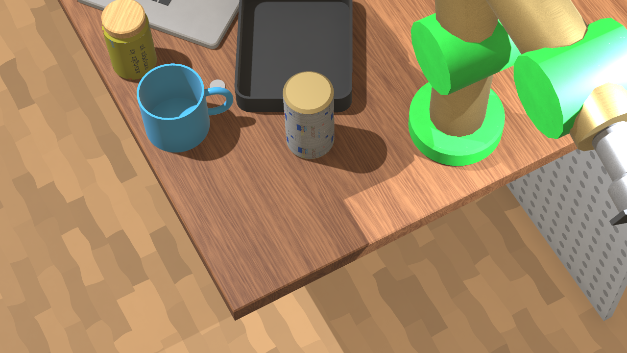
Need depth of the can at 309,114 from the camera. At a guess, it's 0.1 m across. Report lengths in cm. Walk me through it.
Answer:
Real span ≈ 6.4 cm
Edge pixels: (284, 115), (333, 114)
Span in the image = √((333 − 284)² + (115 − 114)²) = 49 px
Focal length ≈ 1250 px
Distance from the camera = focal length × real span / span in the image = 1250 × 6.4 / 49 = 163.3 cm
